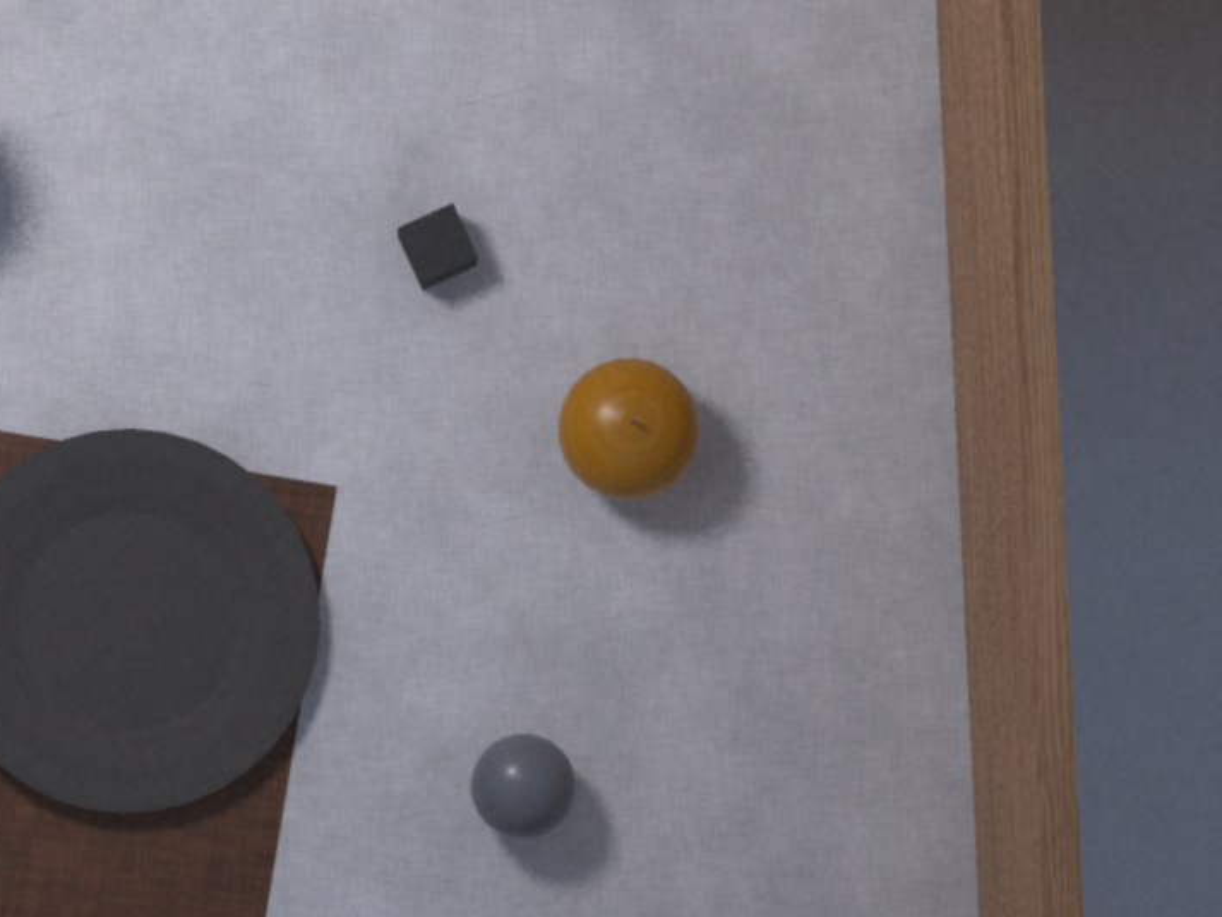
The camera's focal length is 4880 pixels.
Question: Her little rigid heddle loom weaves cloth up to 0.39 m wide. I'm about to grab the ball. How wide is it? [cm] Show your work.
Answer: Distance ≈ 269.3 cm
Opposite edges: (472, 785), (575, 785)
Size in pixels = 575 - 472 = 103 px
True size = distance × size in pixels / focal length = 269.3 × 103 / 4880 = 5.7 cm
